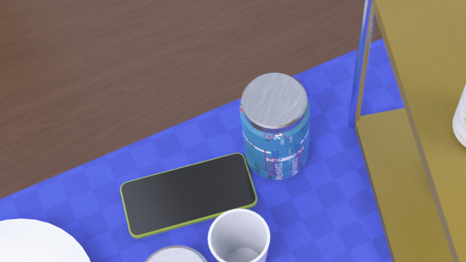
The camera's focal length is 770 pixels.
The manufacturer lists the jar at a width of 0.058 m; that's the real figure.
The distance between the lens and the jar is 0.647 m.
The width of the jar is 0.058 m.
